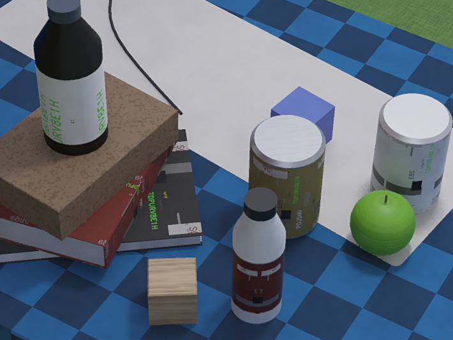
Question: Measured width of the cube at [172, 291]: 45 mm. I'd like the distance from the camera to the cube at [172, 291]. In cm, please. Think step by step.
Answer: Real size = 4.5 cm, as given
Endpoints: (148, 291), (197, 290)
Size in pixels = √((197 − 148)² + (291 − 290)²) = 49 px
Focal length ≈ 1300 px
Depth = focal length × real size ÷ size in pixels = 1300 × 4.5 ÷ 49 = 119.4 cm
